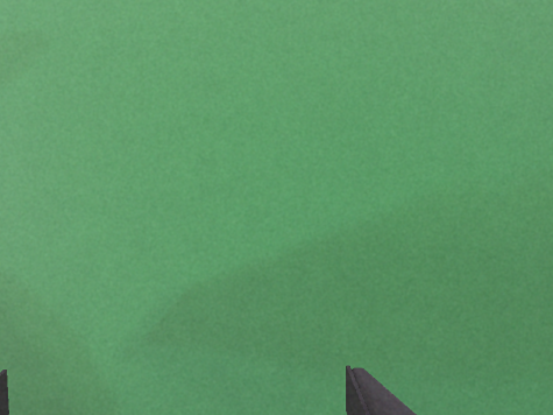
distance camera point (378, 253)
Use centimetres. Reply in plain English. The camera sees point (378, 253) at a depth of 16.9 centimeters.
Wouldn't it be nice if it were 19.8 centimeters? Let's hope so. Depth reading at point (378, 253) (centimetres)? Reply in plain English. Relative to the camera, point (378, 253) sits at a depth of 16.9 centimeters.
